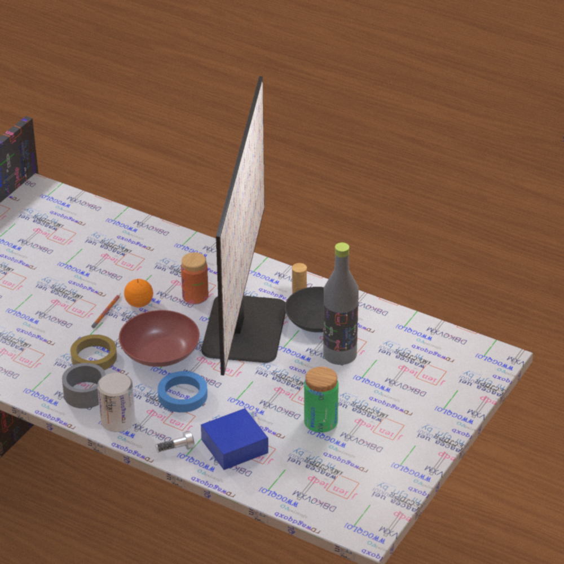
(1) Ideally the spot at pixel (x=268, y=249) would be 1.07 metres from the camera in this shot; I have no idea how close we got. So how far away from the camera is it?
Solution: 5.63 metres
